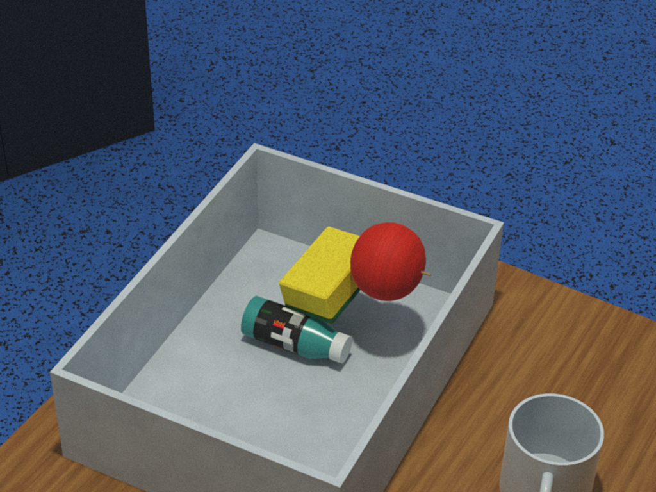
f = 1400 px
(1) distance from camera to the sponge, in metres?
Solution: 1.45 m
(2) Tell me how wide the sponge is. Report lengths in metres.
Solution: 0.09 m
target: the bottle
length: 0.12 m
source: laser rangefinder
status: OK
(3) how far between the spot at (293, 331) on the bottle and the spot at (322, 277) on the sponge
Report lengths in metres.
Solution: 0.07 m
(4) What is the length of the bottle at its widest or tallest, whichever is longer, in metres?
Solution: 0.12 m
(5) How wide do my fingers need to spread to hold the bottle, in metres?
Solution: 0.04 m
